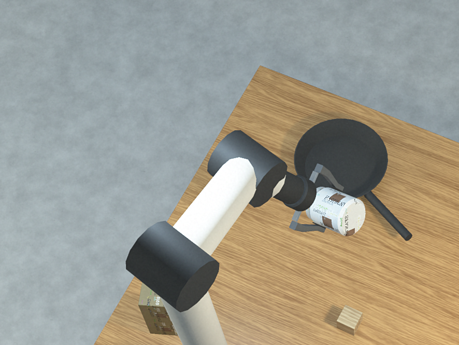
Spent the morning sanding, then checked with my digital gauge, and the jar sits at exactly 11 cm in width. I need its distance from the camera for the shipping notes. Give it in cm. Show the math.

Actual span = 11.0 cm (given)
Edge pixels: (314, 201), (362, 222)
Apparent span = √((362 − 314)² + (222 − 201)²) = 52 px
Focal length ≈ 1120 px
Distance from the camera = focal length × actual span / apparent span = 1120 × 11.0 / 52 = 236.9 cm
